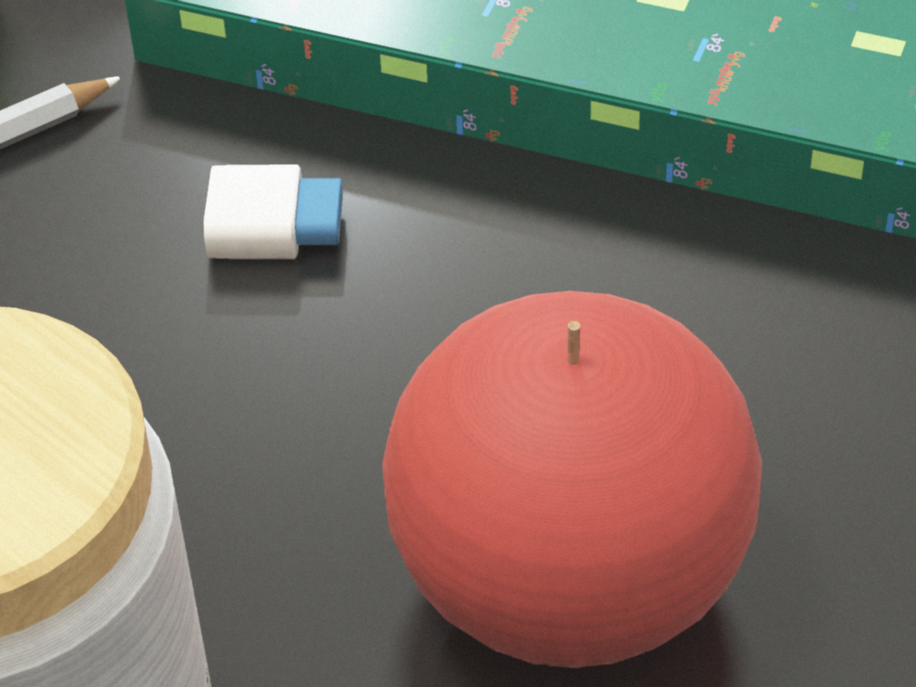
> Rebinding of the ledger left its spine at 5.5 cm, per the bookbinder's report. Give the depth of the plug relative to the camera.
57.4 cm.
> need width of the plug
3.4 cm.
